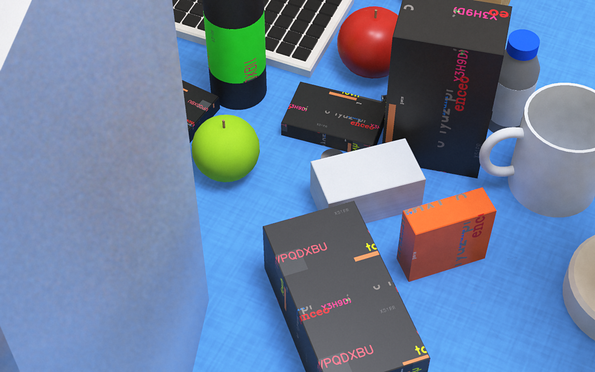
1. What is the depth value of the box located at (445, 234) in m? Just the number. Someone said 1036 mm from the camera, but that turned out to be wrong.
0.926
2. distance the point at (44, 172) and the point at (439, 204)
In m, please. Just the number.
0.523
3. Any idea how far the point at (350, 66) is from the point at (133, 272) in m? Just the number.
0.512
